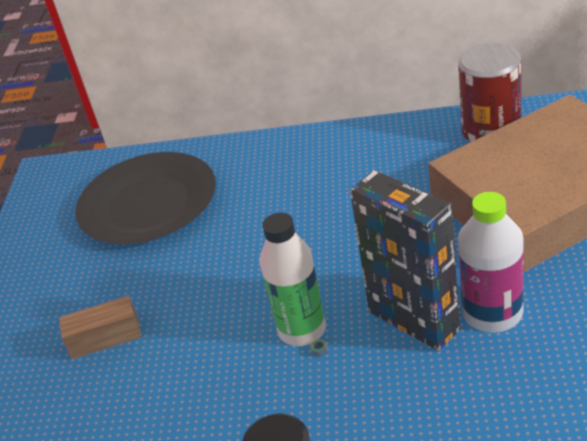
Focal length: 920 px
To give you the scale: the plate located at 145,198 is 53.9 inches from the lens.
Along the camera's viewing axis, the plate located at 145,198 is 53.9 inches out.
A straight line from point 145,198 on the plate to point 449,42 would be 30.2 inches long.
